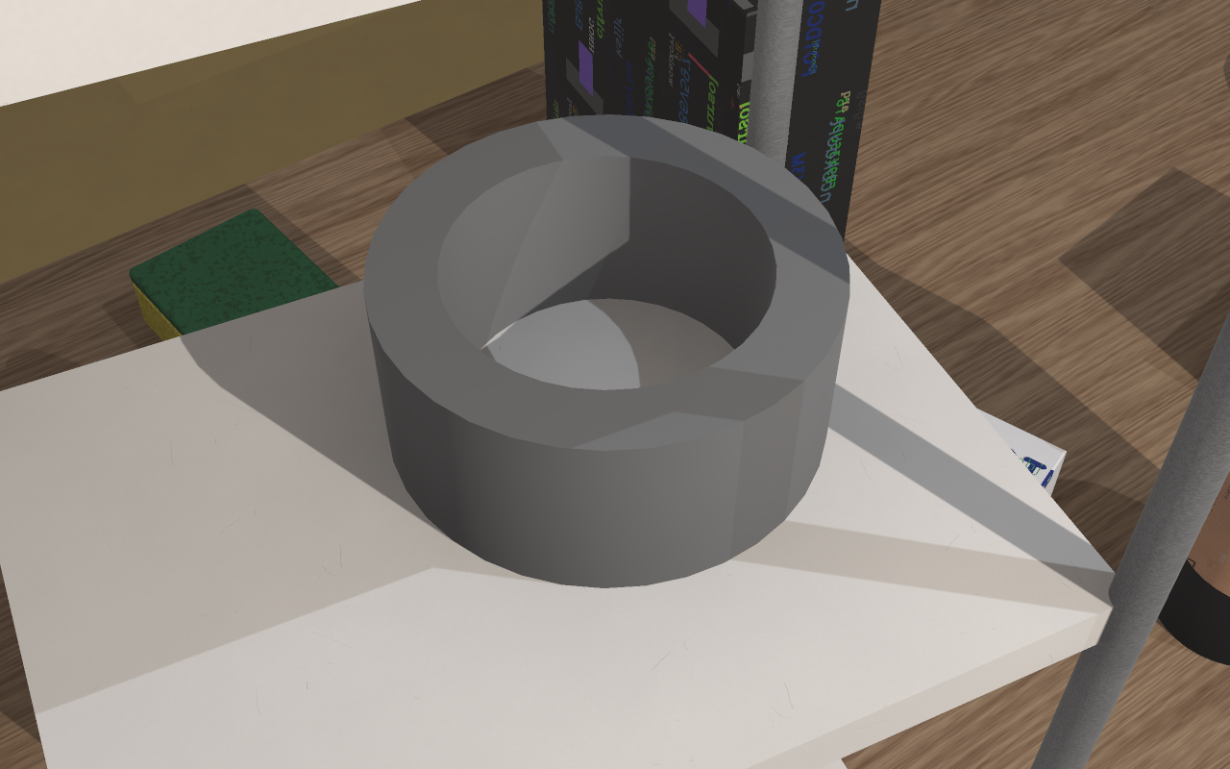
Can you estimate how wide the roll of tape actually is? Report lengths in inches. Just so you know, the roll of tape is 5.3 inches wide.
5.3 inches

